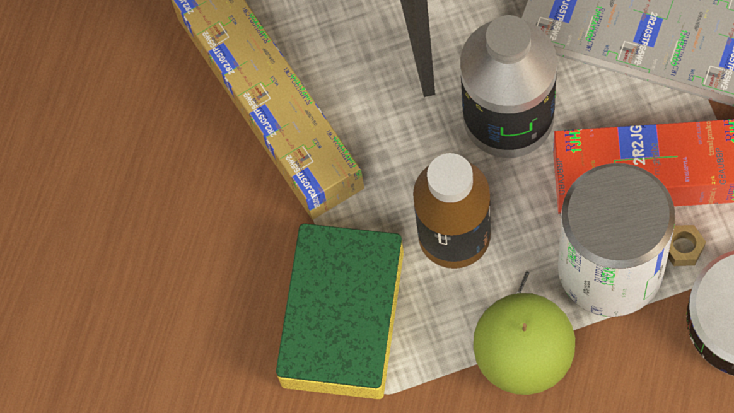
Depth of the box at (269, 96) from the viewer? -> 1.41 meters
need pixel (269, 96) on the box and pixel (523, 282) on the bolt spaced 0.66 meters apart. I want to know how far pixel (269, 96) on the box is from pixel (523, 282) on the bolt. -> 0.22 meters
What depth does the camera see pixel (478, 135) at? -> 1.4 meters
